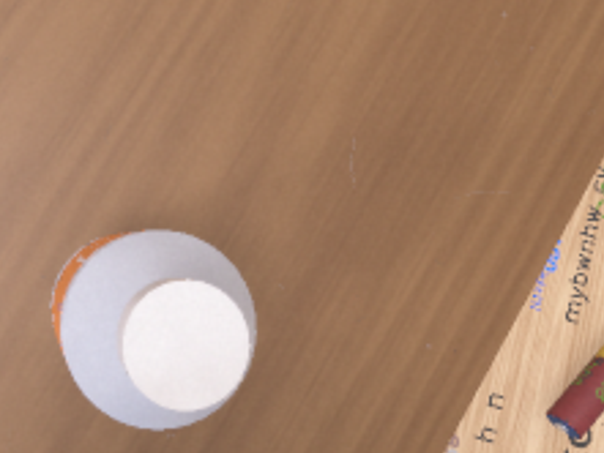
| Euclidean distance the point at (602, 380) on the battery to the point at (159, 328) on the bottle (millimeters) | 217 |
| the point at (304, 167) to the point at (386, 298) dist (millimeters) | 60 |
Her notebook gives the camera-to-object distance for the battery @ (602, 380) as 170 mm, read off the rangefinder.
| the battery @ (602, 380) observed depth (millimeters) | 170 |
